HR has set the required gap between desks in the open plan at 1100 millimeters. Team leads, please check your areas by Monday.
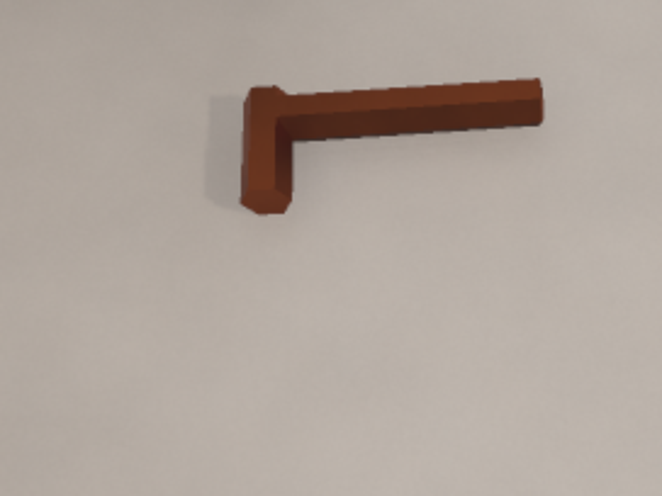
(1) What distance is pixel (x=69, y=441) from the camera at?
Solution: 174 millimeters
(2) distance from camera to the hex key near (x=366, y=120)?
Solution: 190 millimeters
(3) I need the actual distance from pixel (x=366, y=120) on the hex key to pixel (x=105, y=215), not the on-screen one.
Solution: 53 millimeters
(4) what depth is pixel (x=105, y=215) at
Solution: 197 millimeters
